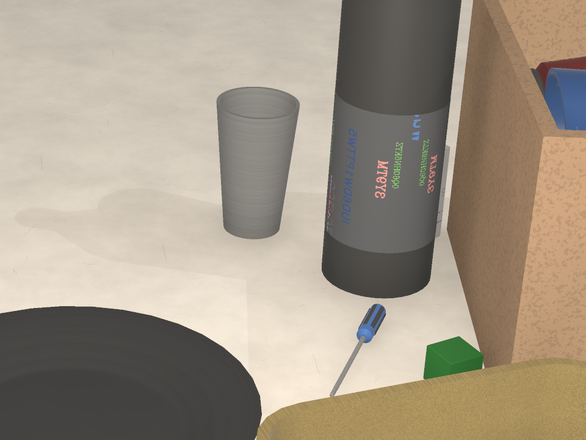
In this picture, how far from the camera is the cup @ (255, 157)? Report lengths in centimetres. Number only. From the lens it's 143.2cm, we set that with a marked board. 143.2
